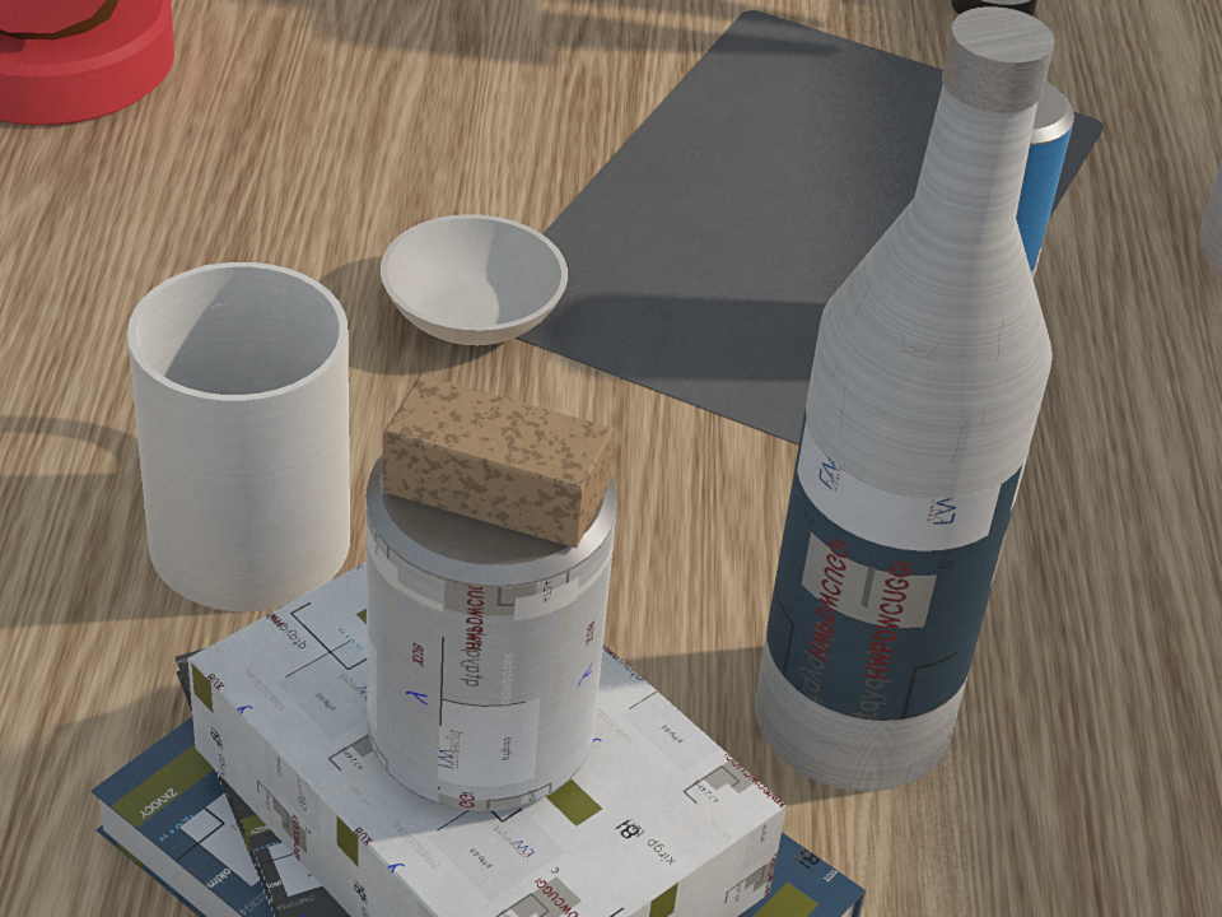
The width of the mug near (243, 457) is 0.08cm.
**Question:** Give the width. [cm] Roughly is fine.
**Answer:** It looks closer to 8cm, so I'd double-check that 0.08cm.

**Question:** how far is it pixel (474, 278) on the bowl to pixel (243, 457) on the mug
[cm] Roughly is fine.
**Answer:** I'd say 24cm.

